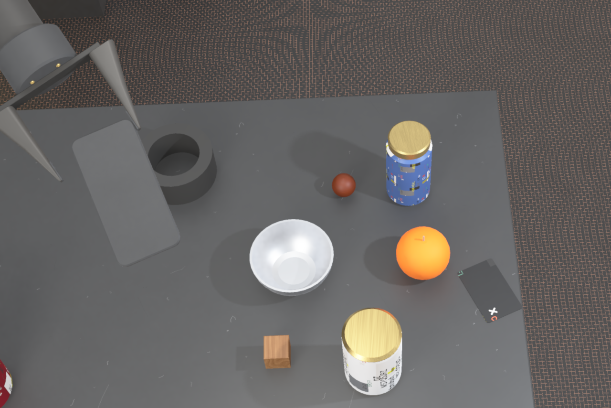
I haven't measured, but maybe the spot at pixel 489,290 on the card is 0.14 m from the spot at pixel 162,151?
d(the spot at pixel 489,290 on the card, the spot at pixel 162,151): 0.52 m
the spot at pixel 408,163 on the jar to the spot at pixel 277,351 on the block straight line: 0.31 m
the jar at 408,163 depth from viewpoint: 1.44 m
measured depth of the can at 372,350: 1.3 m
